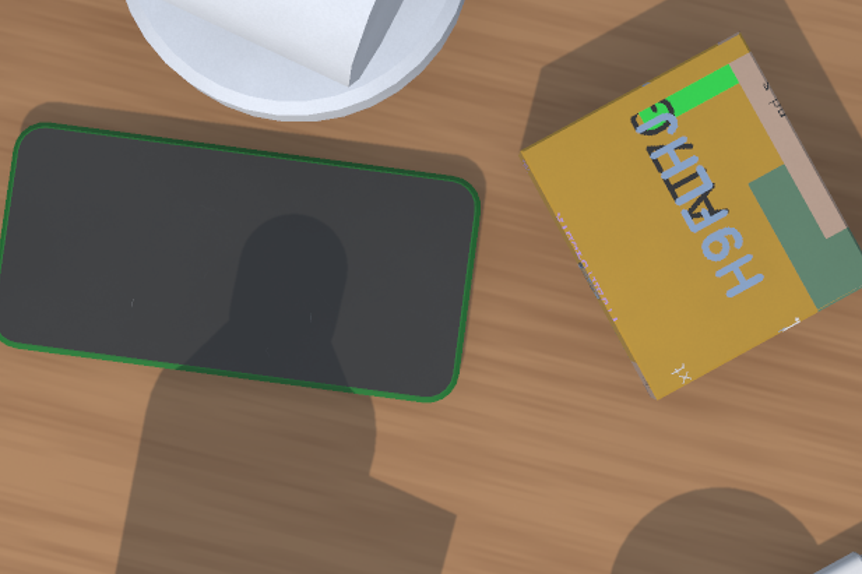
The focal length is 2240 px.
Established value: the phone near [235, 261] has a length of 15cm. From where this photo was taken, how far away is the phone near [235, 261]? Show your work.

Physical size ≈ 15.0 cm (your figure)
Edges: (1, 231), (468, 293)
Size in pixels = sqrt((468 - 1)^2 + (293 - 231)^2) = 471 px
Distance from the camera = focal length * physical size / size in pixels = 2240 * 15.0 / 471 = 71.3 cm
